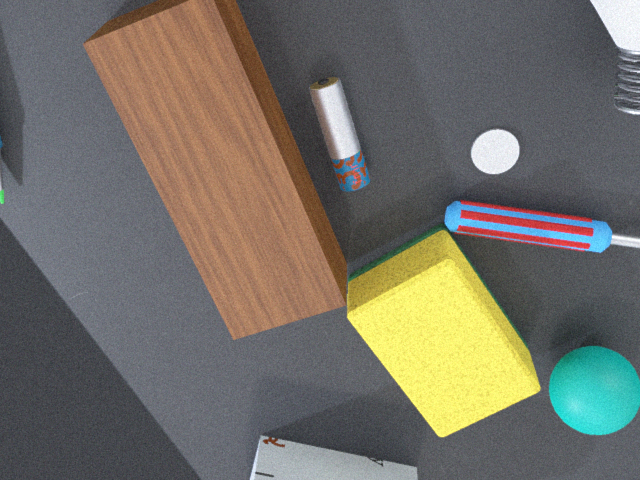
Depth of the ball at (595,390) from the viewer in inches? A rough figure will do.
Roughly 16 inches
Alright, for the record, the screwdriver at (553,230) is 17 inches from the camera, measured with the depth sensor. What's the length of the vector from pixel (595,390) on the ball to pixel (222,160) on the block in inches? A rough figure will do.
Roughly 9 inches
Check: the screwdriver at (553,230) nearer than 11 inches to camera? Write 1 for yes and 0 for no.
0
